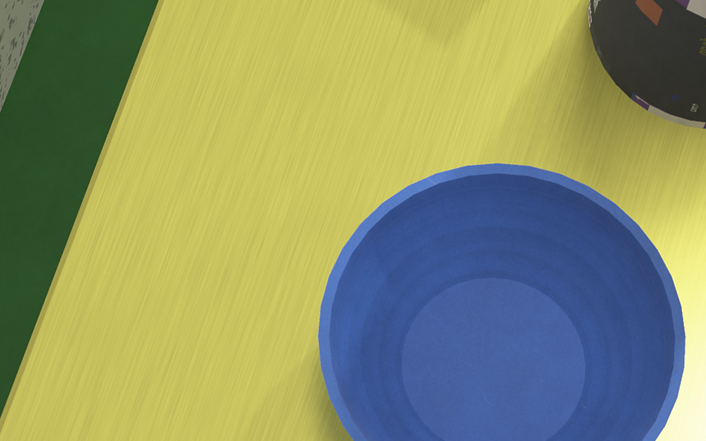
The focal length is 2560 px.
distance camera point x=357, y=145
Somewhere near 74.8cm.
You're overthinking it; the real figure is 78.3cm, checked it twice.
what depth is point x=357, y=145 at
That's given as 78.3cm.
